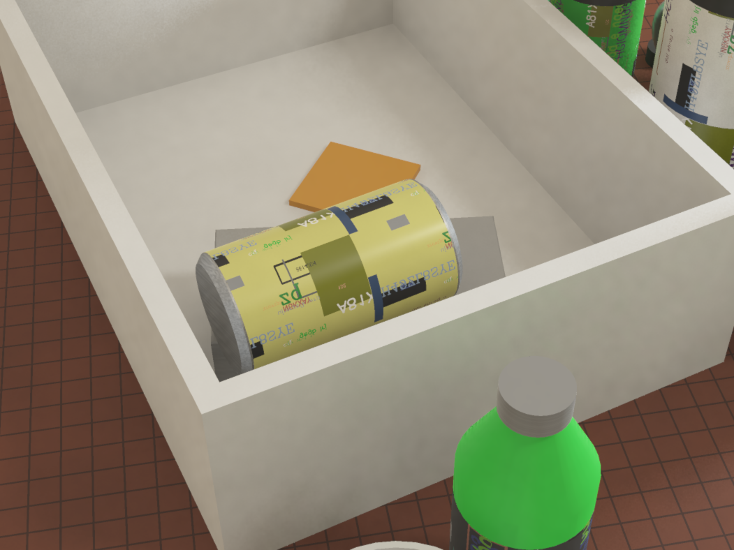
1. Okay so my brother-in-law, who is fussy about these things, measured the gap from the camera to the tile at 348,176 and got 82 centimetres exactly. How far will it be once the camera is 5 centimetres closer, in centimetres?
77 centimetres.
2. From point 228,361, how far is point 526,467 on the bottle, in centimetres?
Roughly 20.6 centimetres.
